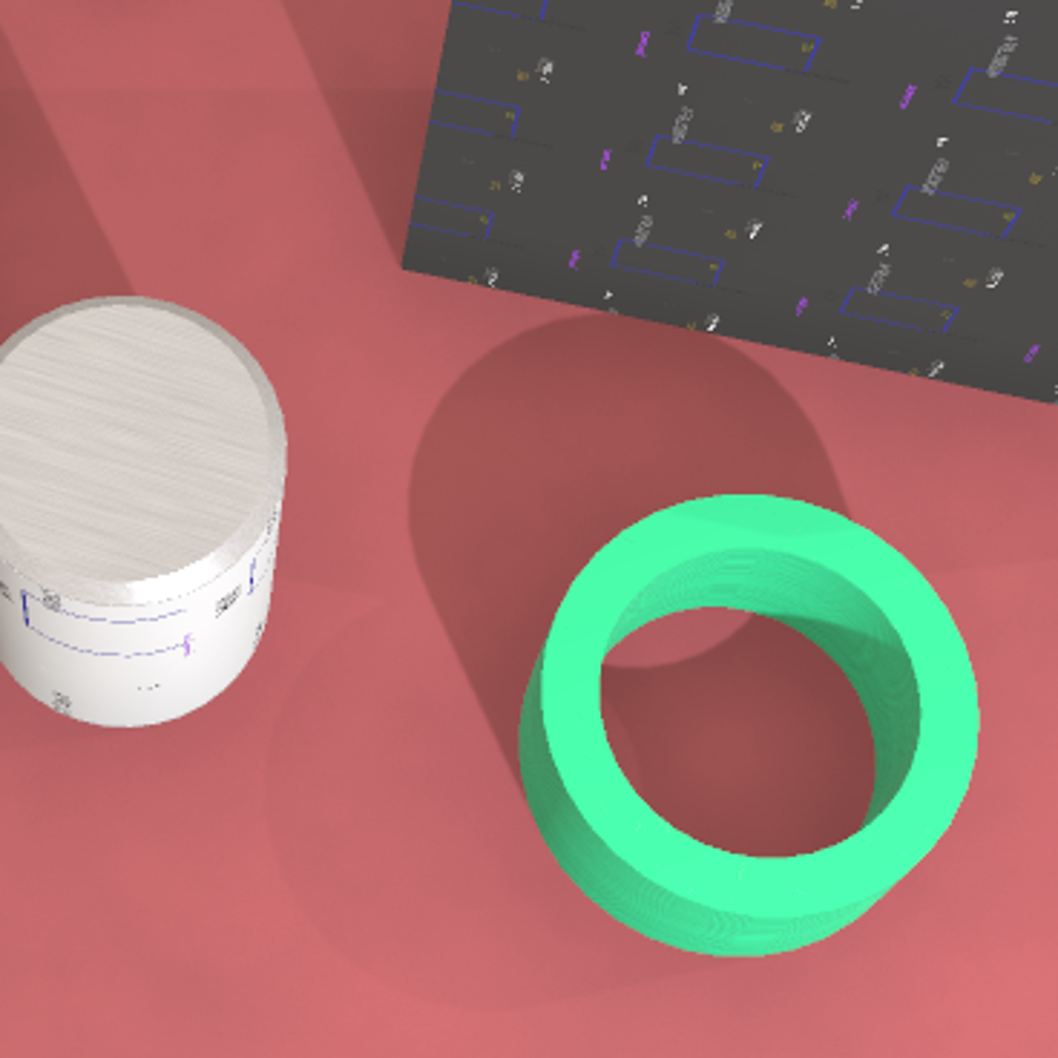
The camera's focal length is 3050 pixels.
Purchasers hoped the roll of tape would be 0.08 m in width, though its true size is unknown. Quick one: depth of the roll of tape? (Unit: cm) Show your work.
Actual size: about 11.1 cm
Edges: (578, 886), (903, 560)
Size in pixels = sqrt((903 - 578)^2 + (886 - 560)^2) = 460 px
Distance = focal length * actual size / size in pixels = 3050 * 11.1 / 460 = 73.6 cm
